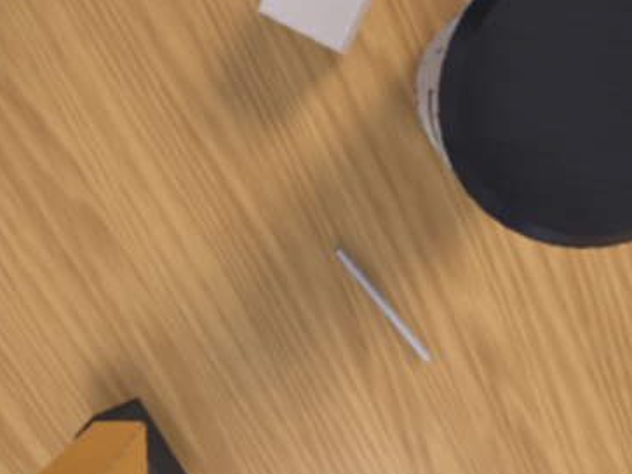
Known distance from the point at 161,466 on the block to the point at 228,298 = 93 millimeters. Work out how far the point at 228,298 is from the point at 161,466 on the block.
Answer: 93 millimeters.
